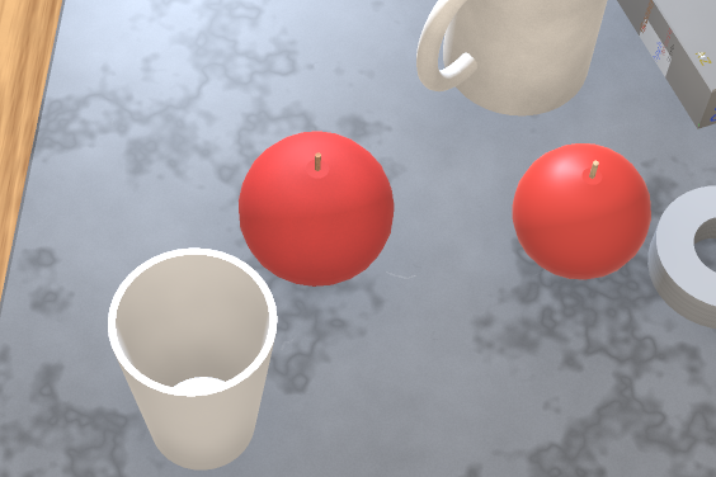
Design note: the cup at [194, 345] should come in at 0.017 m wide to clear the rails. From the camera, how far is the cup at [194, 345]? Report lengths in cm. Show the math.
True size ≈ 6.2 cm
Endpoints: (109, 338), (265, 373)
Size in the image = √((265 − 109)² + (373 − 338)²) = 160 px
Focal length ≈ 1590 px
Depth = focal length × true size ÷ size in the image = 1590 × 6.2 ÷ 160 = 61.6 cm
